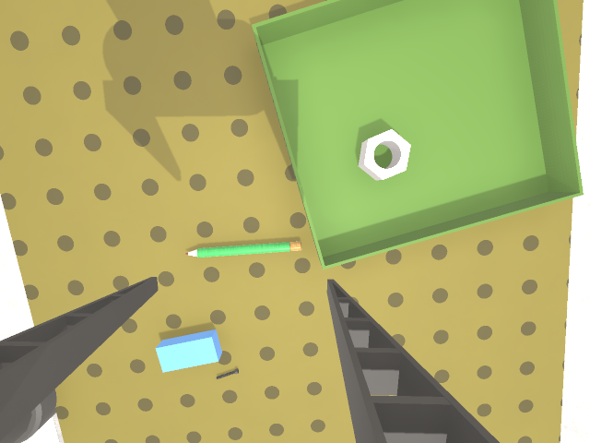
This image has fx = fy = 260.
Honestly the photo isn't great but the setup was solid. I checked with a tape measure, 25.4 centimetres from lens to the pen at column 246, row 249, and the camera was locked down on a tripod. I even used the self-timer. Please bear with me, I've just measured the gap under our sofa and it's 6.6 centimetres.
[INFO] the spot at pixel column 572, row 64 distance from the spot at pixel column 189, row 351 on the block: 46.3 centimetres
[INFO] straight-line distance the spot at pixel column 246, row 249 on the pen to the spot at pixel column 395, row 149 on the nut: 17 centimetres
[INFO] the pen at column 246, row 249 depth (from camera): 25.4 centimetres
